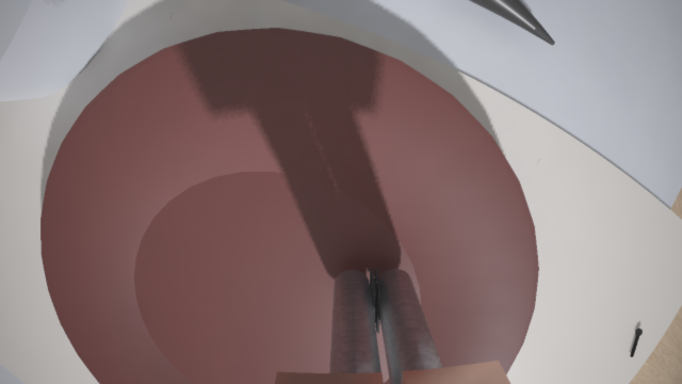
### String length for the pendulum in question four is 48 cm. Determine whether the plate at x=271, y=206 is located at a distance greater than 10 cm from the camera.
Yes.

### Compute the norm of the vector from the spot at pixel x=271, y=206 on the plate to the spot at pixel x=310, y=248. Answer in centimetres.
About 2 cm, straight-line.

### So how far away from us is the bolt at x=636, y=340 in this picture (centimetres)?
I'd say 15 cm.

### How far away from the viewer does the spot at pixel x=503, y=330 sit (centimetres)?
13 cm.

